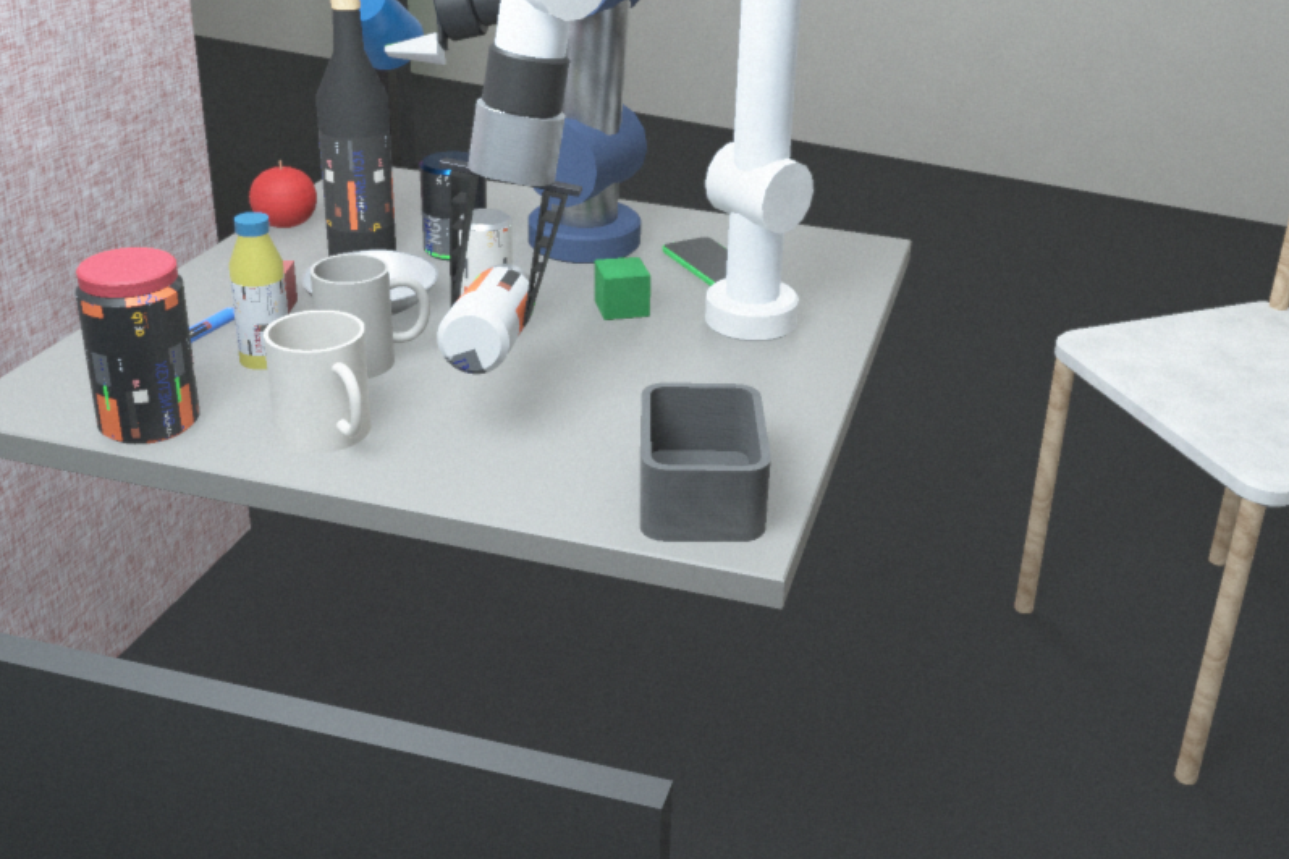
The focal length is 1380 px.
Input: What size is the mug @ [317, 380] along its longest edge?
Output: 0.128 metres
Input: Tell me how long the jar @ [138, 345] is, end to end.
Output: 0.167 metres
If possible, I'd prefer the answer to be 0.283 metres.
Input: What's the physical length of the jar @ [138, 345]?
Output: 0.167 metres
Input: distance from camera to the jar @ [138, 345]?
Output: 1.149 metres
